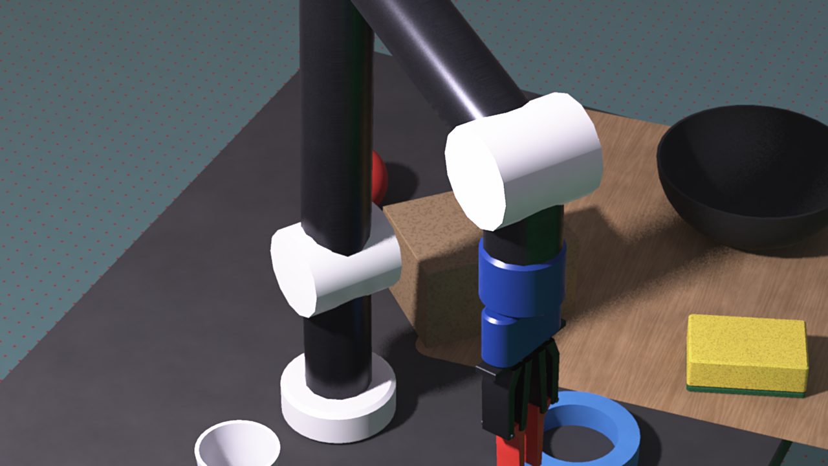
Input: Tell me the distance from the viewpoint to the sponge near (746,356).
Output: 216 cm
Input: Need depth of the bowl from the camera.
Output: 243 cm
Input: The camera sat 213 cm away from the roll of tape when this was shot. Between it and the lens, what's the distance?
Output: 213 cm
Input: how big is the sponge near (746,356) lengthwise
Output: 11 cm
